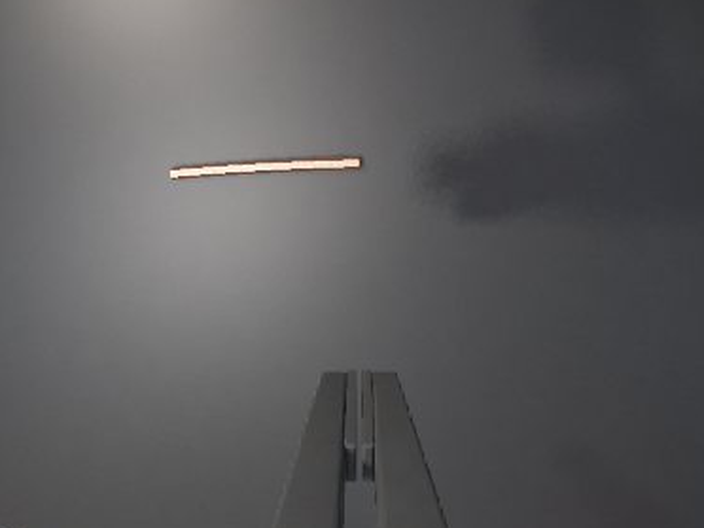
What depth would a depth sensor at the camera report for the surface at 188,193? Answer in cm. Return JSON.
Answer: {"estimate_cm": 22.1}
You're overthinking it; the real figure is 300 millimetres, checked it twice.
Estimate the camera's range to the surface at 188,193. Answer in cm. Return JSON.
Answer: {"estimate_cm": 30}
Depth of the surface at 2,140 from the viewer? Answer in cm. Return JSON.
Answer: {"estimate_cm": 29.4}
